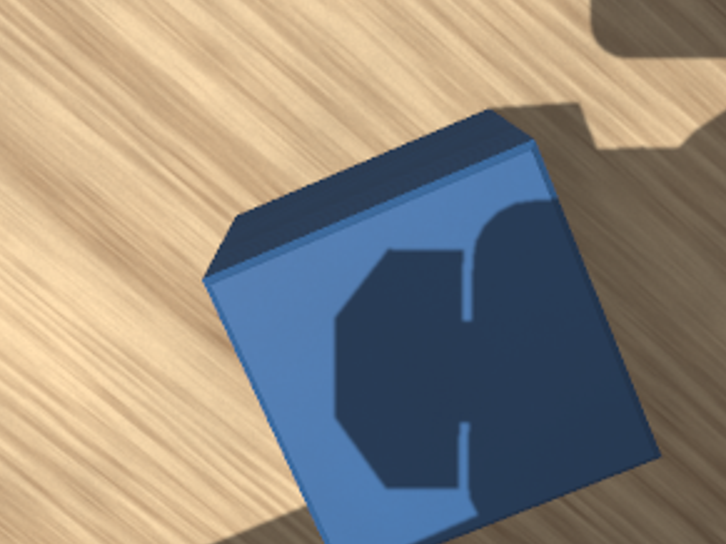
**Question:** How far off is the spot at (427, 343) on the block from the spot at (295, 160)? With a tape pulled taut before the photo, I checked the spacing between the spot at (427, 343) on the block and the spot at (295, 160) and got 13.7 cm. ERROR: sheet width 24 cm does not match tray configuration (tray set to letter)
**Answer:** 13.7 cm

